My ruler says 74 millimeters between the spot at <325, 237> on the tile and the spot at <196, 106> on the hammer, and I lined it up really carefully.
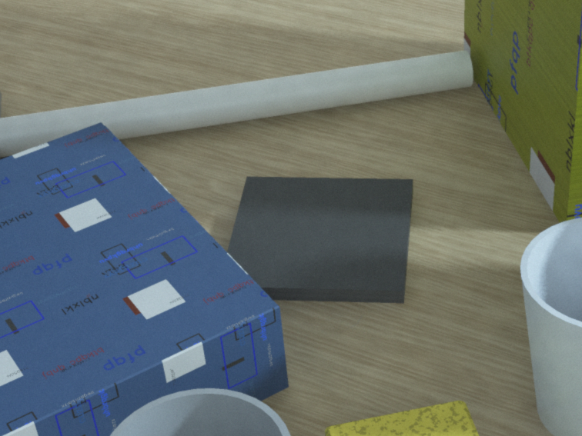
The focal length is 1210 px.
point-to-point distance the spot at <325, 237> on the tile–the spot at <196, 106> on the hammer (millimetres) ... 74
